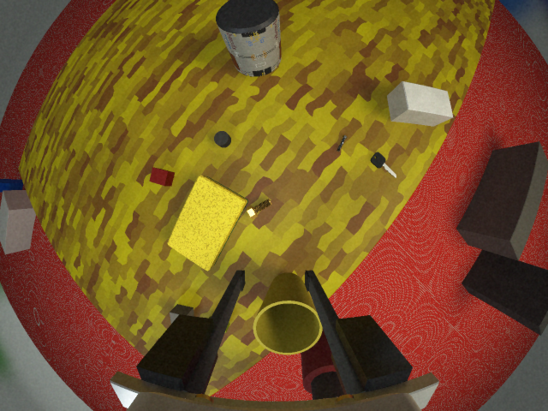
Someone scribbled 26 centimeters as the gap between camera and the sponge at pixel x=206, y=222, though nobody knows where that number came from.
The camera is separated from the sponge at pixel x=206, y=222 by 27 centimeters.
